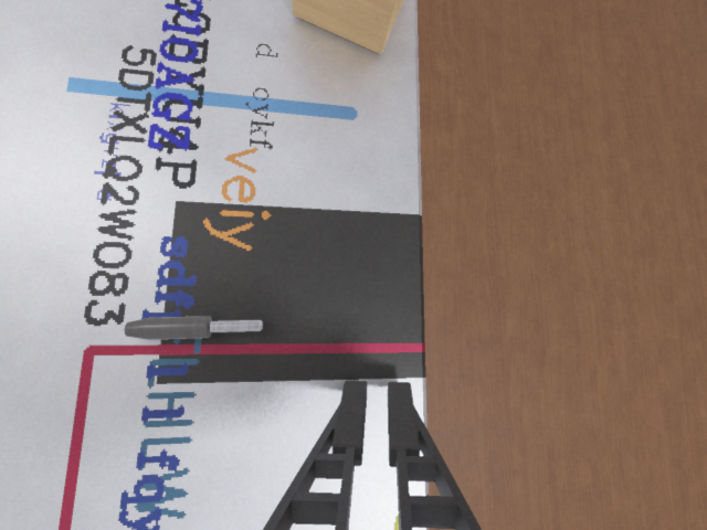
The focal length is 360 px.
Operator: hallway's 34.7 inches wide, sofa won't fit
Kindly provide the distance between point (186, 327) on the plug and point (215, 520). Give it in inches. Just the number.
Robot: 2.6
